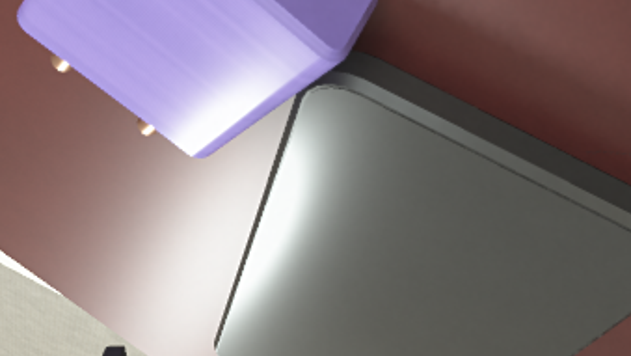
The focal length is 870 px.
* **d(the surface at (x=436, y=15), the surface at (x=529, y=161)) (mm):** 27
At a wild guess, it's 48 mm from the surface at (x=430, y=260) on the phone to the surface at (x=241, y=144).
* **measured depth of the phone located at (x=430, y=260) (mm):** 165
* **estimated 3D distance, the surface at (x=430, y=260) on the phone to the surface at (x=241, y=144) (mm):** 45
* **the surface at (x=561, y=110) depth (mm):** 132
